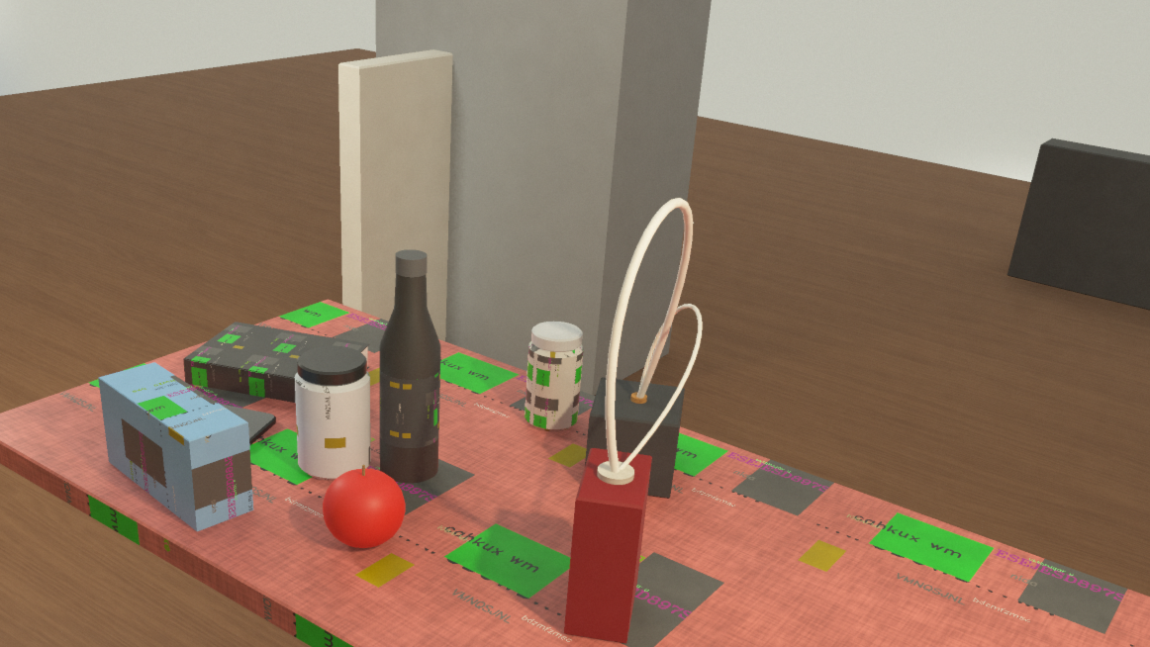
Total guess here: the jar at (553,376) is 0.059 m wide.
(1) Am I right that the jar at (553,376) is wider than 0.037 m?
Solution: Yes
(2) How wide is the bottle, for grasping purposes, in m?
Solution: 0.058 m
